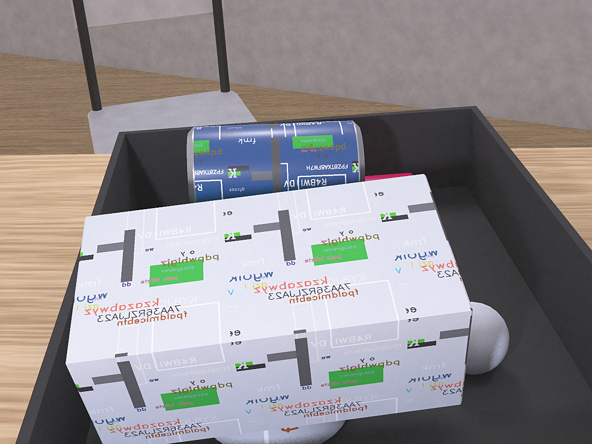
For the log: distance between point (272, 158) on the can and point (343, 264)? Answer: Roughly 7.1 inches in a straight line.
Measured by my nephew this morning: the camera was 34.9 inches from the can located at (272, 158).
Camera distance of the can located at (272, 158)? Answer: 34.9 inches, as you mentioned.
